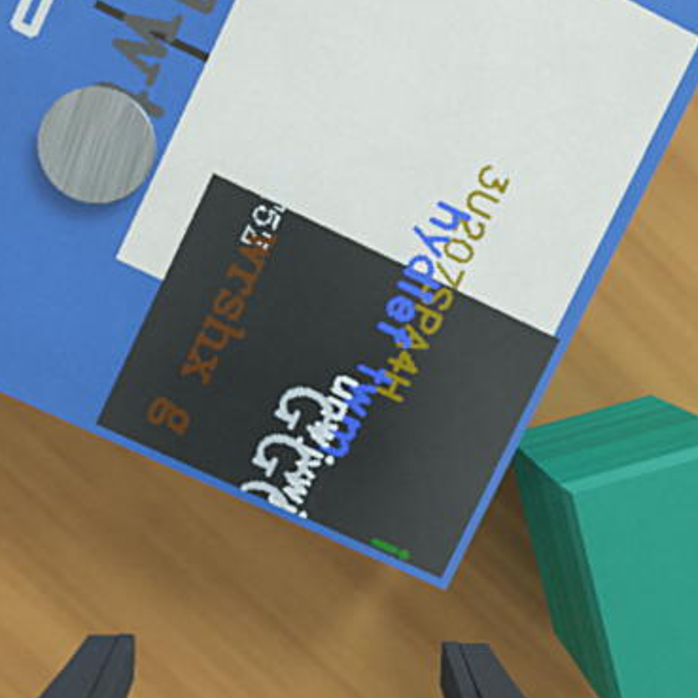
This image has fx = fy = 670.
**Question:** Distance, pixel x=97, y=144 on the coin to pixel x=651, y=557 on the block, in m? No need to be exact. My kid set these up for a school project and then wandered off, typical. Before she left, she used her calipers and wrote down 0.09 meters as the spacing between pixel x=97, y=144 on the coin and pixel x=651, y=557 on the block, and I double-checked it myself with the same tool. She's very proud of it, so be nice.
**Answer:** 0.09 meters.

